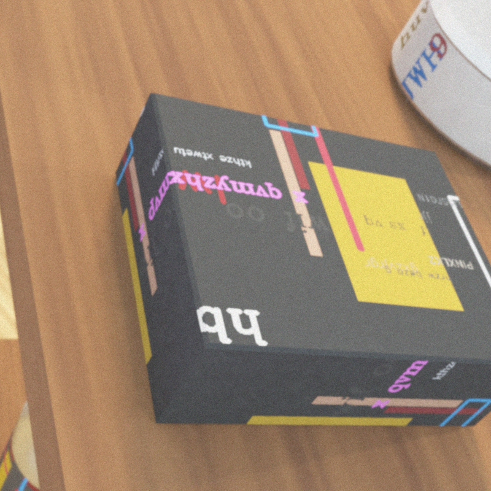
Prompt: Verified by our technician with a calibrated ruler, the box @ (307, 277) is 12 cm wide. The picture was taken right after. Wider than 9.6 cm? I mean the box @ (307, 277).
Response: yes

